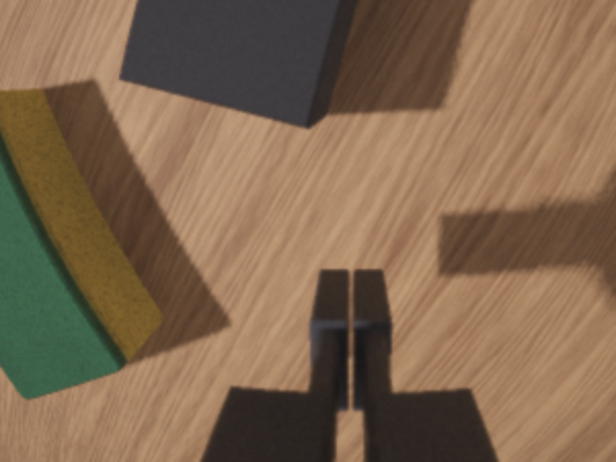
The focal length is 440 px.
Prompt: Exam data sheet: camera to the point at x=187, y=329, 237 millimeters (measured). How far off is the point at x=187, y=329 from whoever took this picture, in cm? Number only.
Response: 23.7

